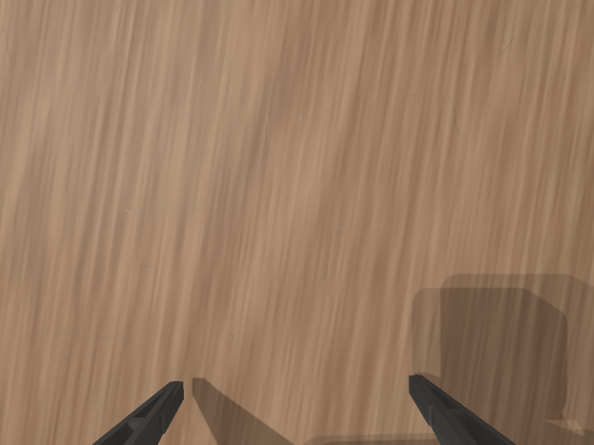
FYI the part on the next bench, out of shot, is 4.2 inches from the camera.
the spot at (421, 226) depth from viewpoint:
4.8 inches
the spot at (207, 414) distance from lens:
4.9 inches
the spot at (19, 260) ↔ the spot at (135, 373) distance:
2.5 inches
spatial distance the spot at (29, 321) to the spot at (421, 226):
6.3 inches
